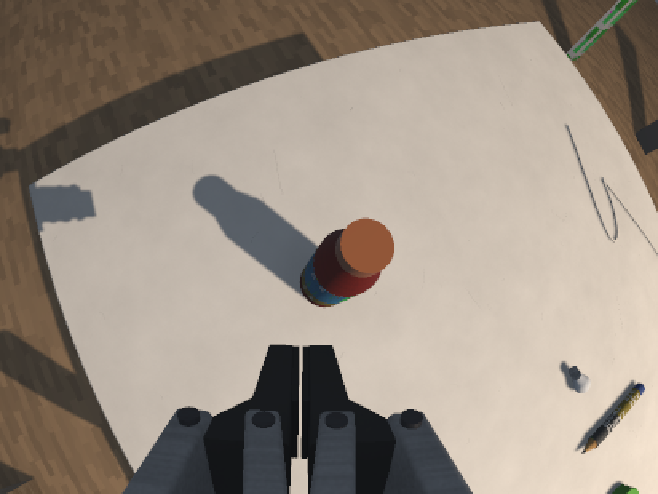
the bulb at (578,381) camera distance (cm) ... 34
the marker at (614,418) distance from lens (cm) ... 34
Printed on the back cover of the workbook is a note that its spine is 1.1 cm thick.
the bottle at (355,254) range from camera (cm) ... 20
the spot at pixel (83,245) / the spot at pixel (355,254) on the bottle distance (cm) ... 25
